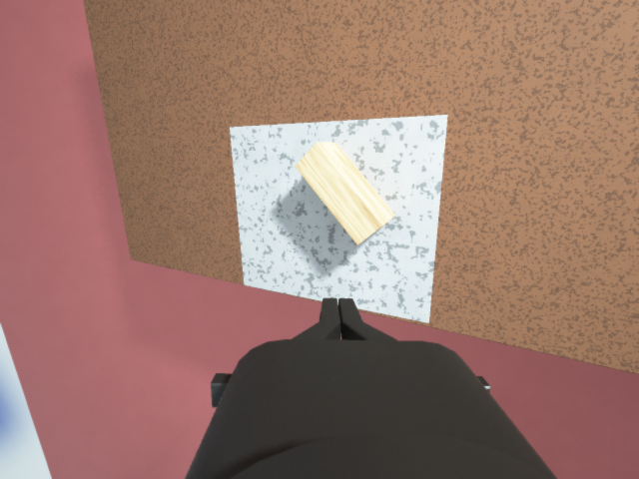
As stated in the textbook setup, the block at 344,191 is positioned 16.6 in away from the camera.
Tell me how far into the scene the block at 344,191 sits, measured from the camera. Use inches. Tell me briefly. Along the camera's viewing axis, the block at 344,191 is 16.6 in out.
